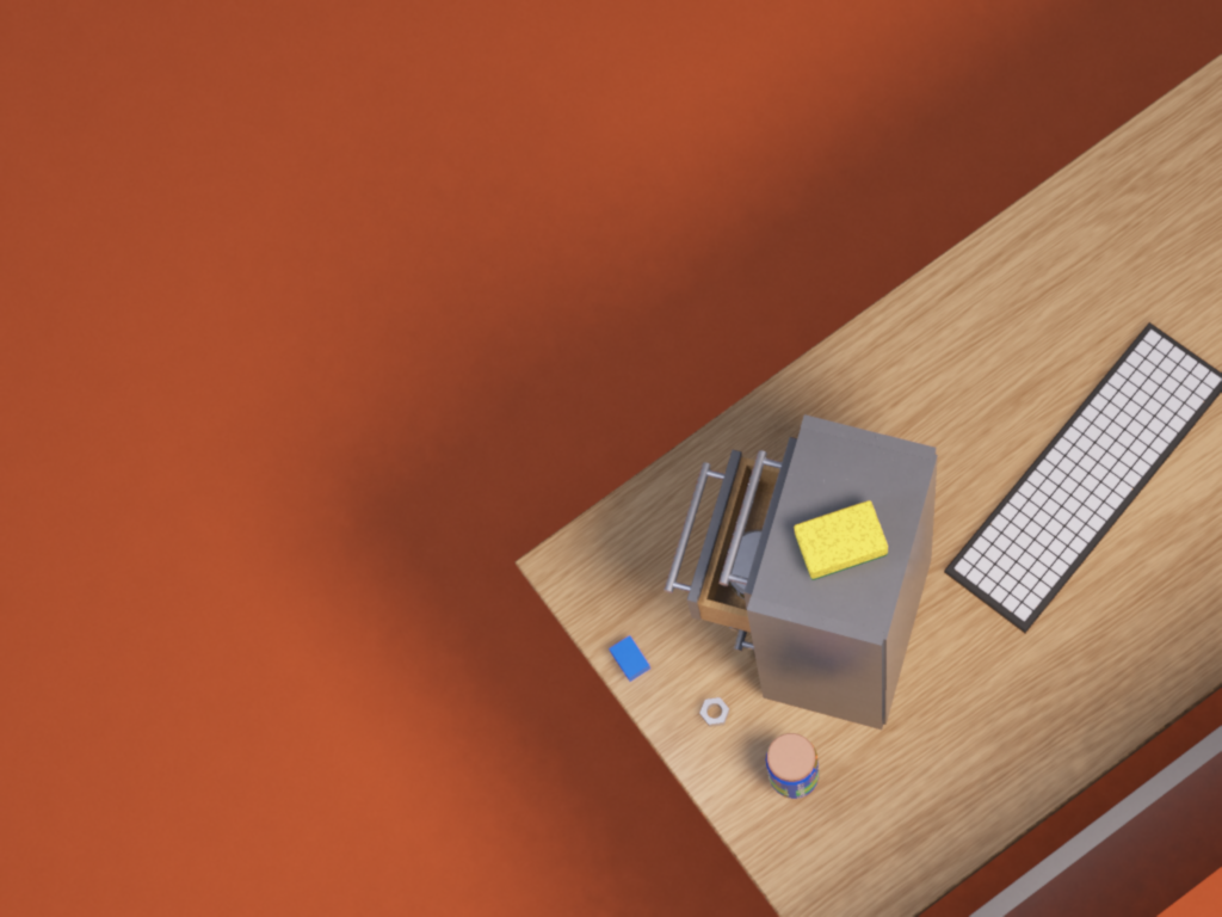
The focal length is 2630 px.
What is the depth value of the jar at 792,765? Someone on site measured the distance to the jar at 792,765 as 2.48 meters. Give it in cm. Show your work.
Depth = 248.0 cm (from the question)
There's nothing to calculate: the depth is 248.0 cm.
